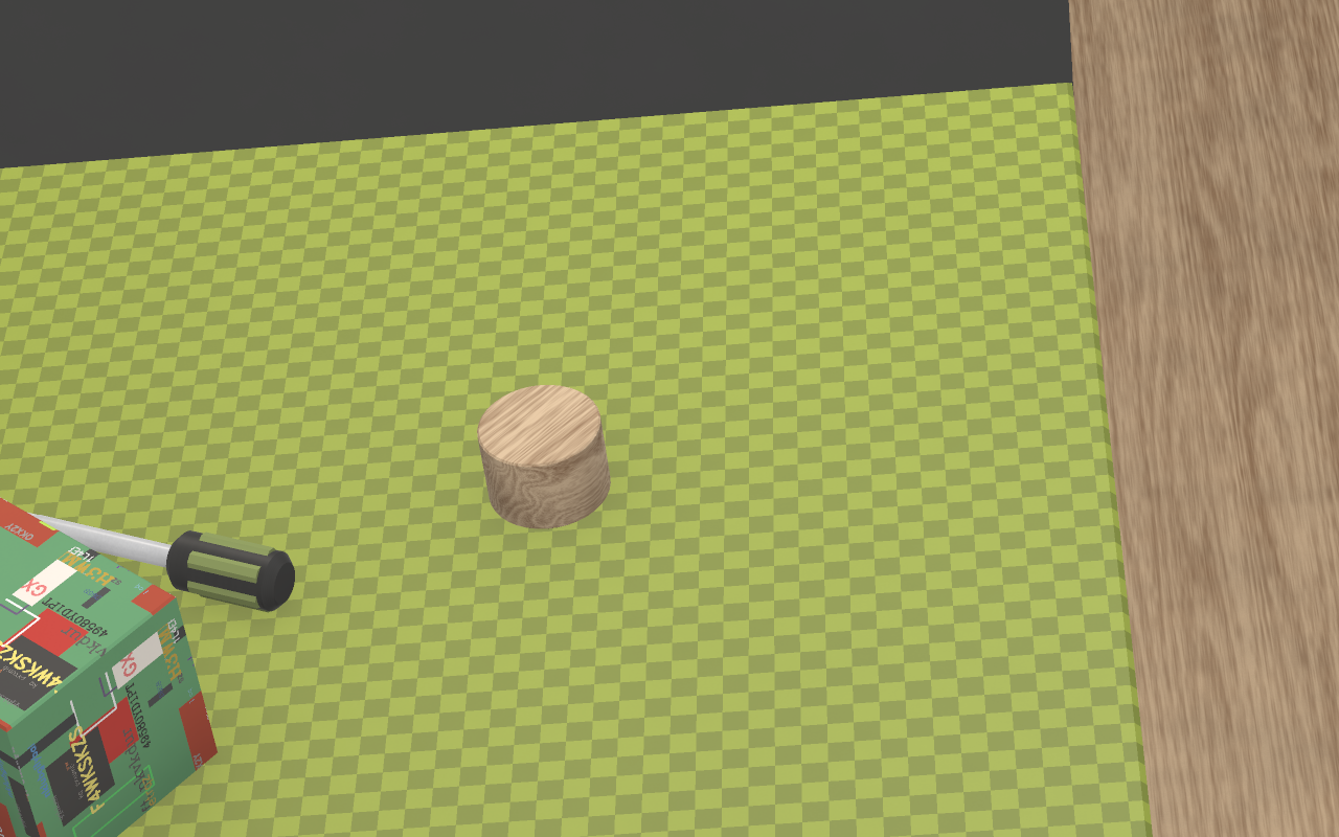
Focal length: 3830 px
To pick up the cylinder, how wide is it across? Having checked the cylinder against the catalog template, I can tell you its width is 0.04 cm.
Roughly 0.04 meters. The 0.04 cm figure must have the wrong number or unit.
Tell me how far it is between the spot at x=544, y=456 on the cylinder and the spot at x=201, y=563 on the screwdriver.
0.12 meters
